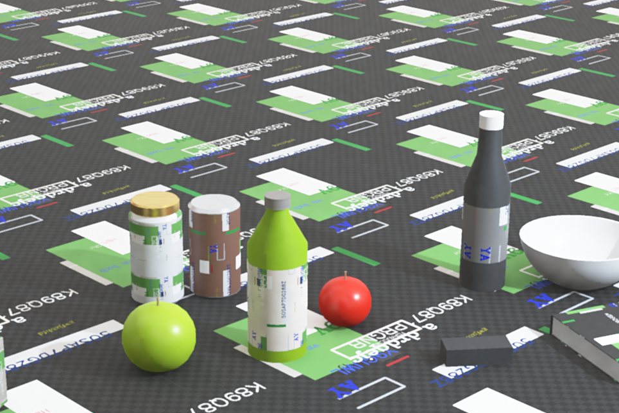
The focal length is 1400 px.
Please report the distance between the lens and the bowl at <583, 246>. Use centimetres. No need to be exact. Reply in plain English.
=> The range from the camera to the bowl at <583, 246> is 191 centimeters.
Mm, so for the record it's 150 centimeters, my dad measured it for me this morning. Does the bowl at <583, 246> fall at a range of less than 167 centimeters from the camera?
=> yes
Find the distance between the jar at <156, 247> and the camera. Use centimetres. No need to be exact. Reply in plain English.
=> In camera coordinates, the jar at <156, 247> has a depth of 136 centimeters.
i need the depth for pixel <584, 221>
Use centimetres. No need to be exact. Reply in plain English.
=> The depth of pixel <584, 221> is 150 centimeters.
